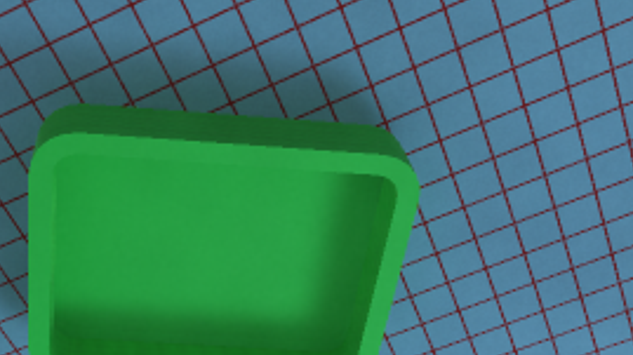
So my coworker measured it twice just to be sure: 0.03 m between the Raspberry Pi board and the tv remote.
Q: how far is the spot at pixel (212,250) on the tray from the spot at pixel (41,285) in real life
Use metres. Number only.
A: 0.046
